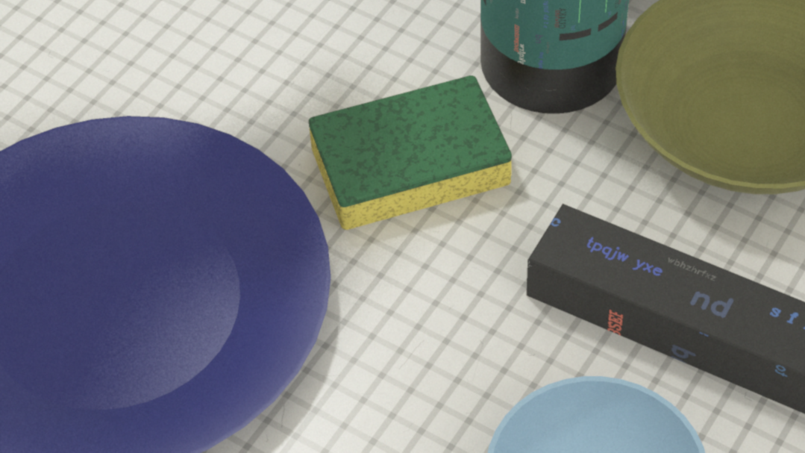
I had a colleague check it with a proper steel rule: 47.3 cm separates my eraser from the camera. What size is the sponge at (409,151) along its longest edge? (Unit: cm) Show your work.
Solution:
Depth: about 102.4 cm
Opposite edges: (322, 175), (499, 126)
Apparent span = sqrt((499 - 322)^2 + (175 - 126)^2) = 184 px
Focal length: about 1790 px
Physical span = depth * apparent span / focal length = 102.4 * 184 / 1790 = 10.5 cm
